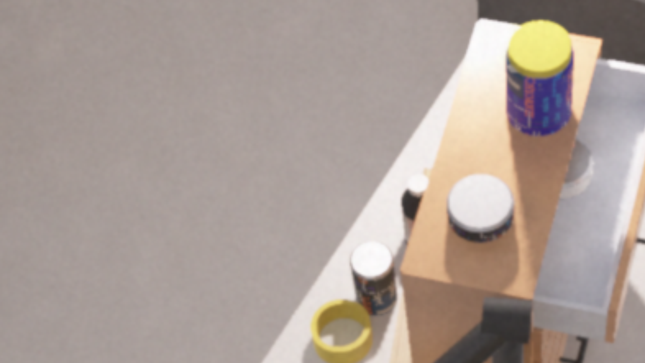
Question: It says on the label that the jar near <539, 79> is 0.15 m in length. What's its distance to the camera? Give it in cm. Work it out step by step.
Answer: Actual size = 15.0 cm, as given
Endpoints: (539, 22), (539, 135)
Size in the image = 135 - 22 = 113 px
Focal length ≈ 1650 px
Depth = focal length · actual size / size in the image = 1650 · 15.0 / 113 = 219.0 cm
